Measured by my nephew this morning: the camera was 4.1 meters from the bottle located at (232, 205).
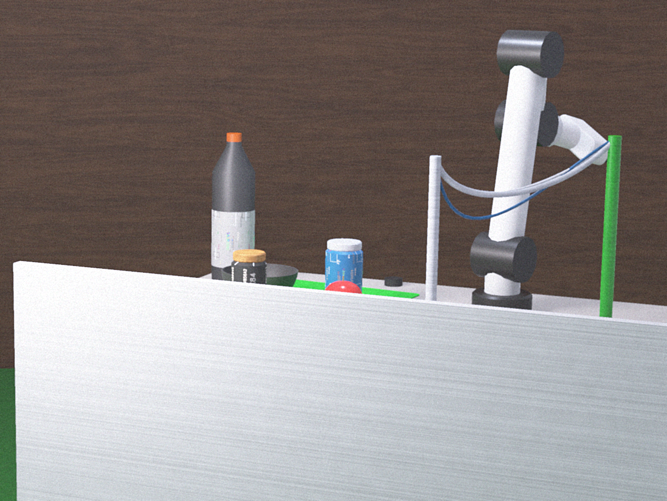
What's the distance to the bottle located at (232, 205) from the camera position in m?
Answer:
That's 4.1 meters.
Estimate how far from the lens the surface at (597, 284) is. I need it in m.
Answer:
The depth is 7.65 meters.
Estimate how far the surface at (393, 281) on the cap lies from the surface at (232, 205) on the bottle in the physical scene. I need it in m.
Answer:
I get 0.49 meters.
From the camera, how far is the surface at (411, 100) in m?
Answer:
That's 7.35 meters.
